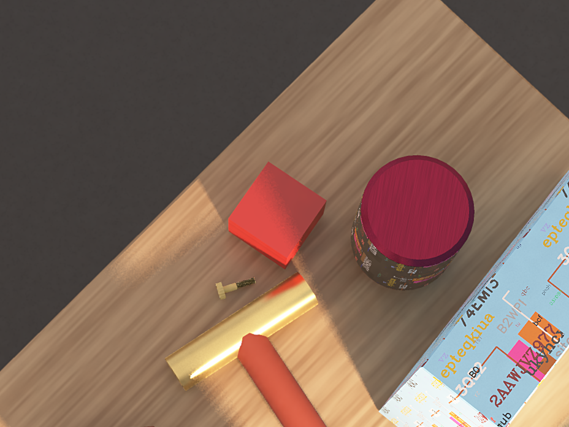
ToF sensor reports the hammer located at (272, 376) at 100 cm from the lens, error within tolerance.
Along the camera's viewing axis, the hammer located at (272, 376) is 100 cm out.
